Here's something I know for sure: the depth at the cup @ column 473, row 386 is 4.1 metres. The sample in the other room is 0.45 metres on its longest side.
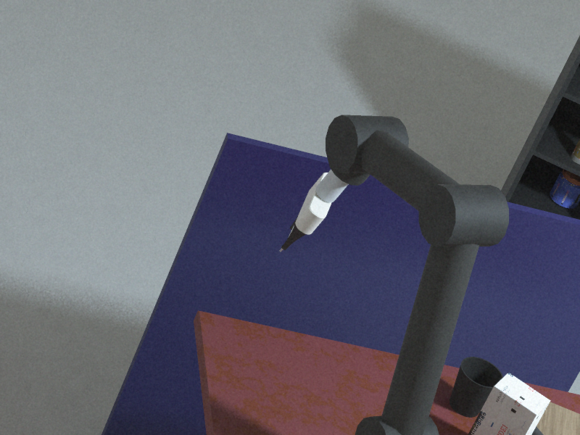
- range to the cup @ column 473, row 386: 4.1 metres
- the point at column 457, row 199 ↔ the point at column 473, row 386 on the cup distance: 0.63 metres
